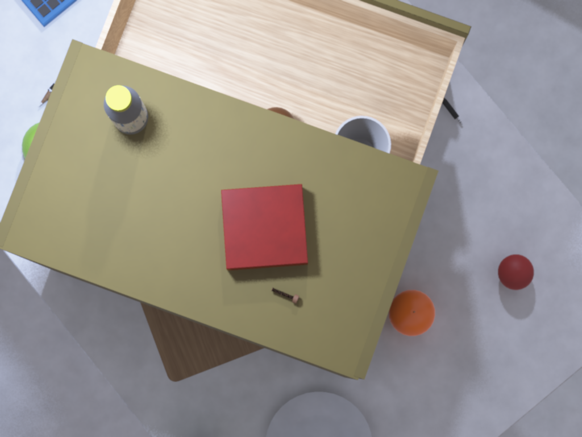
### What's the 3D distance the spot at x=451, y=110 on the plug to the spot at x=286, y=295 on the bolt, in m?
0.59 m.

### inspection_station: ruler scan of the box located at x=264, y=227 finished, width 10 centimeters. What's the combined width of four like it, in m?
0.4 m.

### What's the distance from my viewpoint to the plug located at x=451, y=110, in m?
2.04 m.

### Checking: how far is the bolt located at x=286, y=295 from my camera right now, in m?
1.61 m.

